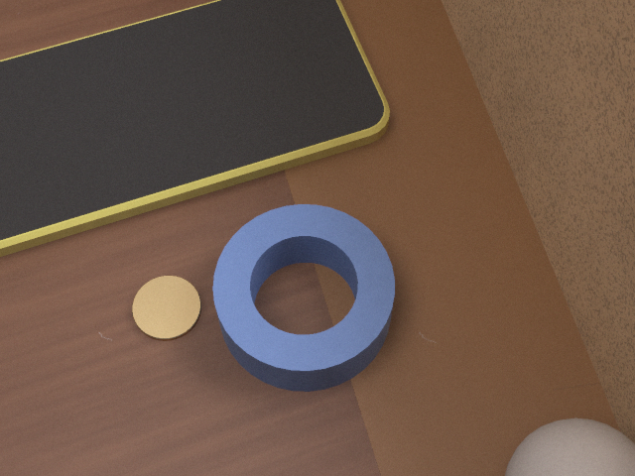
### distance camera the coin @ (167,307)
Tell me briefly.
313 mm.

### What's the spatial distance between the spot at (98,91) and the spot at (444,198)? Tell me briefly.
Straight line: 122 mm.

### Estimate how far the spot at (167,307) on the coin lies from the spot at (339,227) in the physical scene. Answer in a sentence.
It's about 60 mm.

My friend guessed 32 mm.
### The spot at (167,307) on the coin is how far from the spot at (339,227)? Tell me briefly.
Straight line: 60 mm.

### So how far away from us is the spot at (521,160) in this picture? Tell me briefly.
325 mm or so.

